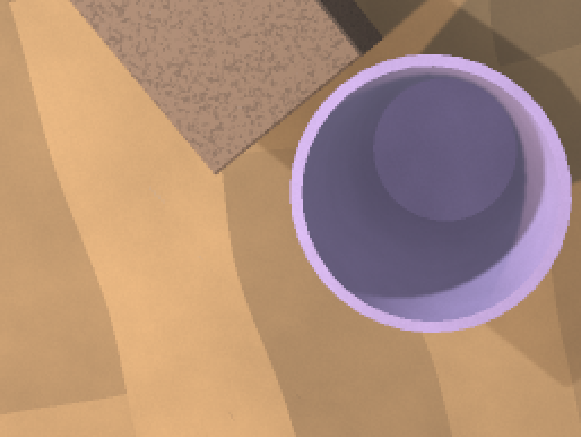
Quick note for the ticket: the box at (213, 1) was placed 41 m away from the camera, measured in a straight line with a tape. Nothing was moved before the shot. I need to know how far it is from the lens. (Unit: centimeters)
About 41.3 cm, going by the photo. Is 41 m a typo?
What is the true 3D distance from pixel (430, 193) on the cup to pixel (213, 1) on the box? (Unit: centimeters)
10.3 cm
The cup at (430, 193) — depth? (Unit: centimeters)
47.8 cm
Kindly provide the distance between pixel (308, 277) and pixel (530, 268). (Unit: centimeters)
11.2 cm
